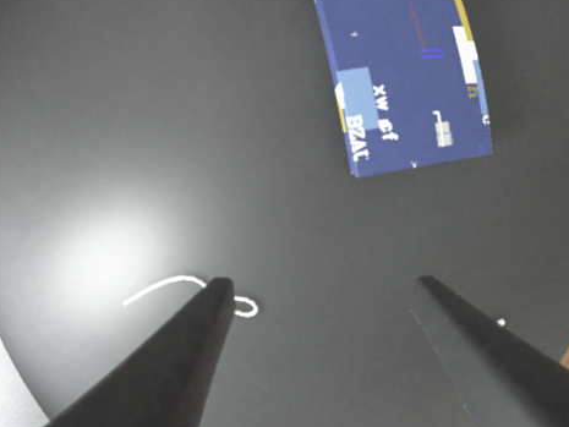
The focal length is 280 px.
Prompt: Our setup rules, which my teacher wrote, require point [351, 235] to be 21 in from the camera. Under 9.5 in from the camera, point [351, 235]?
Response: Yes

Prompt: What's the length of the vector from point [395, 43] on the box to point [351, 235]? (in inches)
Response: Looks like 5.3 in.

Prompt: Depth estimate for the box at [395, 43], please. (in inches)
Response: The box at [395, 43] sits about 5.5 in away.

